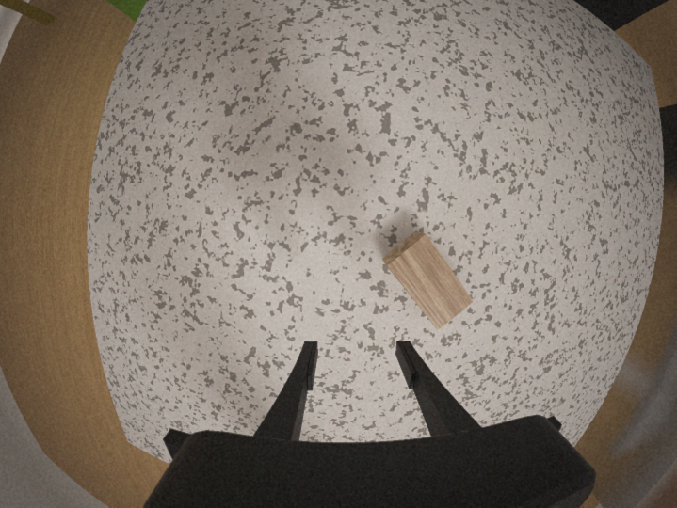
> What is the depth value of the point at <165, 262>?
209 millimetres
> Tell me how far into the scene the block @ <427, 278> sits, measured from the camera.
174 millimetres
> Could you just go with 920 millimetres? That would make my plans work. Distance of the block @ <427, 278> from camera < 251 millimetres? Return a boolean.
true
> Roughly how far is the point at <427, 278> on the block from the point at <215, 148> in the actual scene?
190 millimetres
